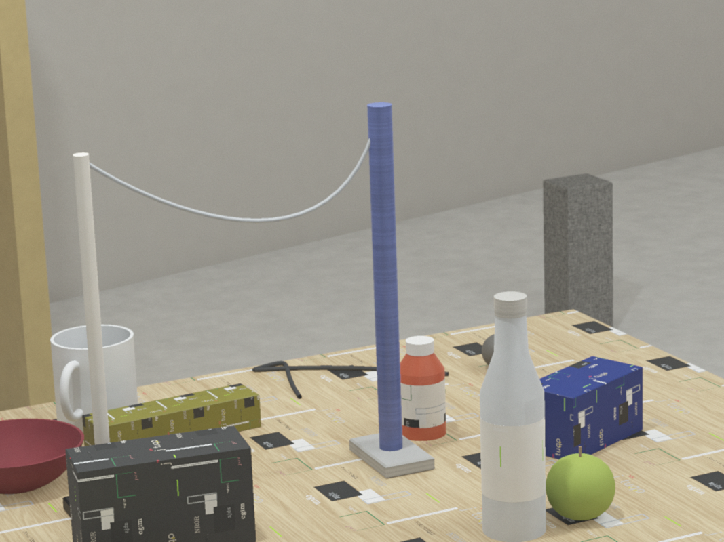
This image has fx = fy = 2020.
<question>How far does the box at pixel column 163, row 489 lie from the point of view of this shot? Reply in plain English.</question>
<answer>Seen from the camera, the box at pixel column 163, row 489 lies at a depth of 1.87 meters.</answer>
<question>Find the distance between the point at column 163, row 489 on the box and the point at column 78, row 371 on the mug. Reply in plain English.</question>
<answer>The straight-line distance between the point at column 163, row 489 on the box and the point at column 78, row 371 on the mug is 0.37 meters.</answer>
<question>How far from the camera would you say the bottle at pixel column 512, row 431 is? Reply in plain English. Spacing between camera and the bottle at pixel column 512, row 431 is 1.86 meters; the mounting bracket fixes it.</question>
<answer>The z-distance from the camera to the bottle at pixel column 512, row 431 is 1.86 meters.</answer>
